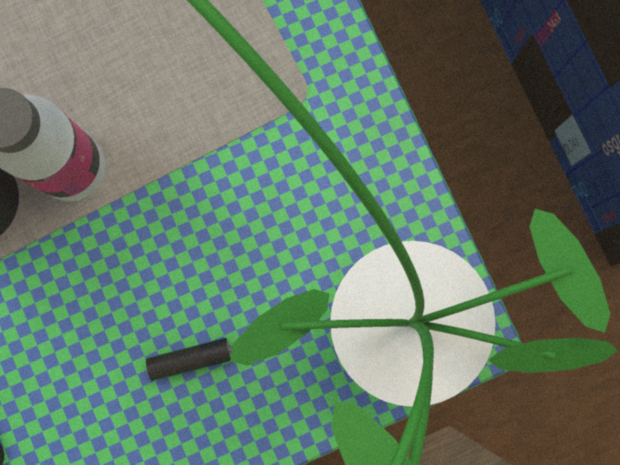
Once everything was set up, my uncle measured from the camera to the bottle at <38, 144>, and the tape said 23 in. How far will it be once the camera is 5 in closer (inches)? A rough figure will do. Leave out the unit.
18
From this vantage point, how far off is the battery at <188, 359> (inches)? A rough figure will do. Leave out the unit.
27
